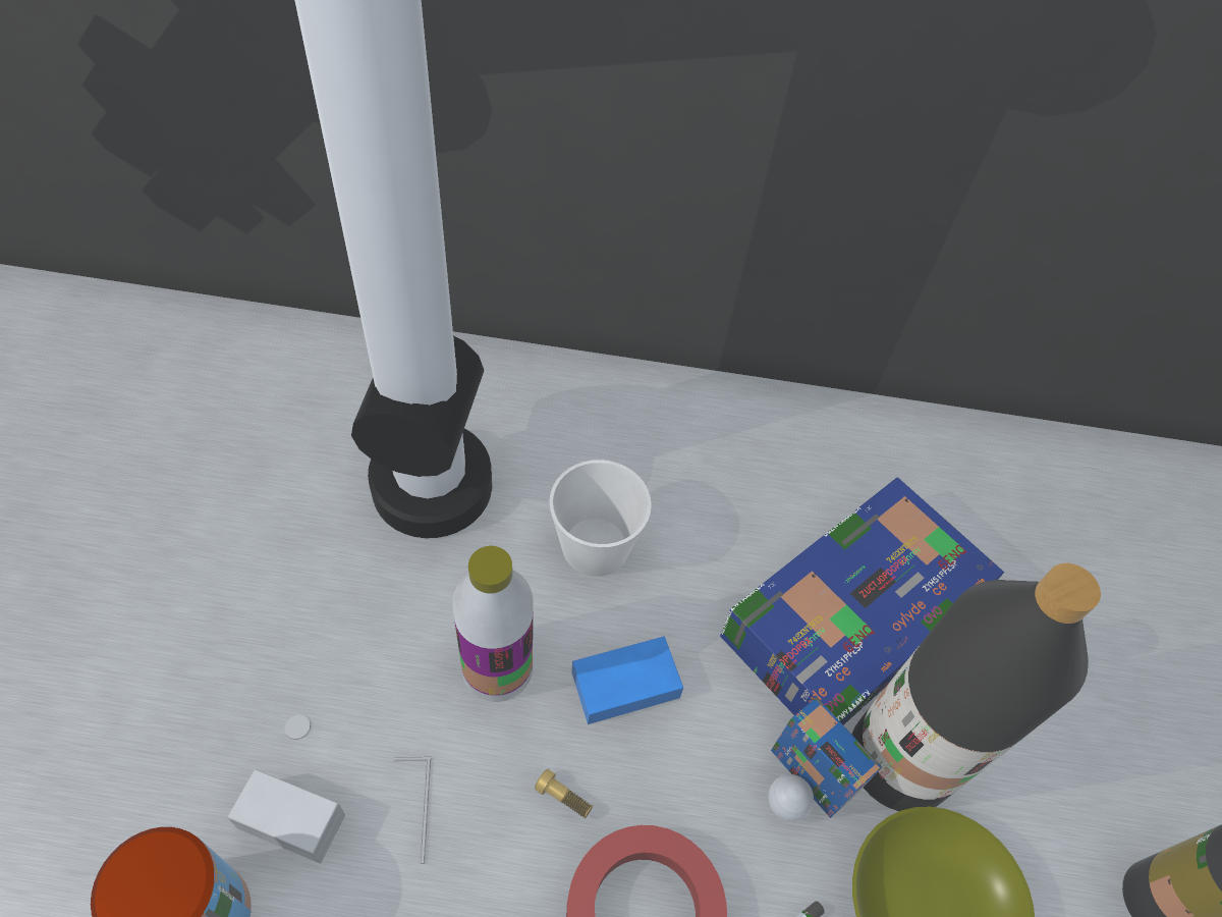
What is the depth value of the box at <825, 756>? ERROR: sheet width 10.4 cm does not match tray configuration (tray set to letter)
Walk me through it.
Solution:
True size ~ 6.8 cm
Edge pixels: (789, 720), (856, 792)
Size in the image = sqrt((856 - 789)**2 + (792 - 720)**2) = 98 px
Focal length ~ 1010 px
Distance from the camera = focal length * true size / size in the image = 1010 * 6.8 / 98 = 70.1 cm
